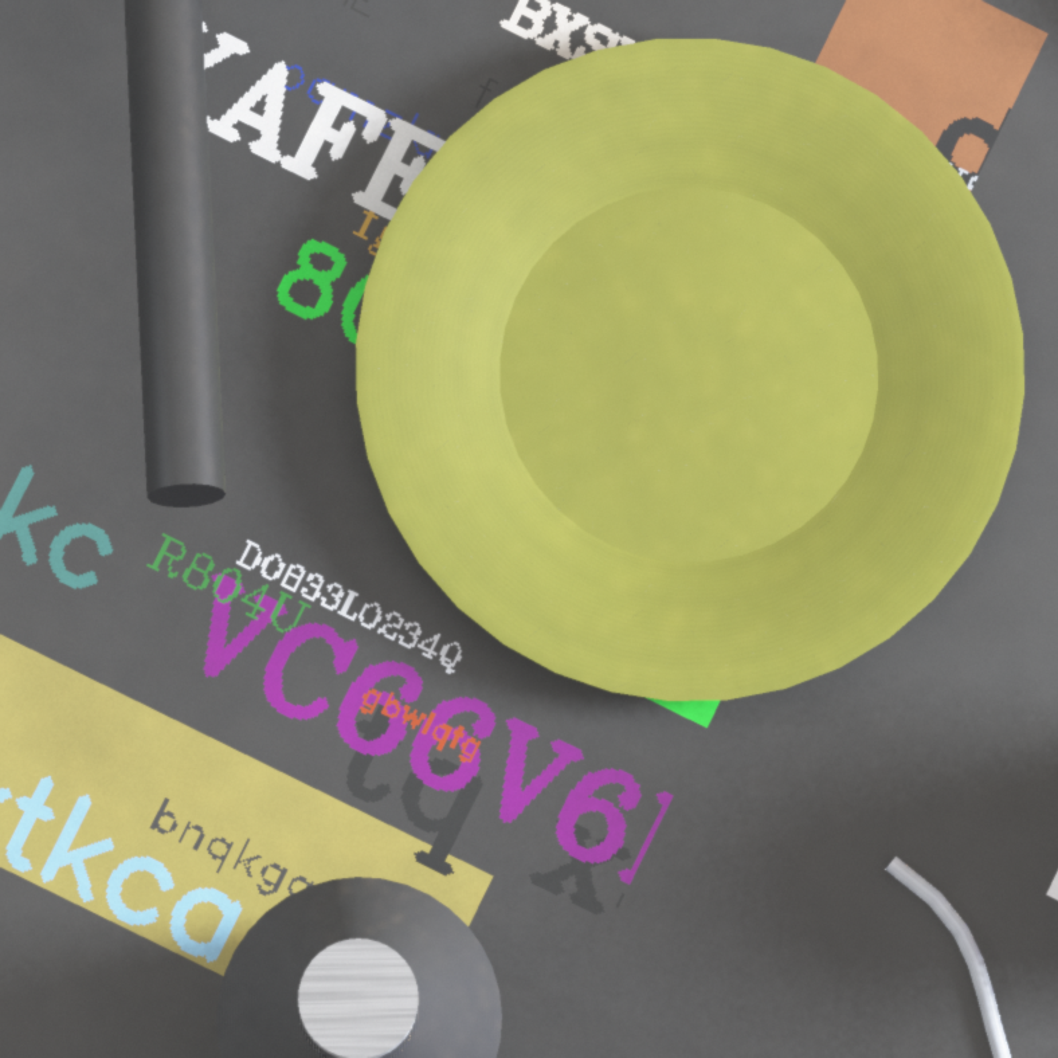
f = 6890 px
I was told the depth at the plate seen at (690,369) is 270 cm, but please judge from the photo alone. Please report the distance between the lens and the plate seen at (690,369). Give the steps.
Physical span: about 19.7 cm
Edges: (357, 369), (1023, 369)
Apparent span = 1023 - 357 = 666 px
Distance = focal length * physical span / apparent span = 6890 * 19.7 / 666 = 203.8 cm
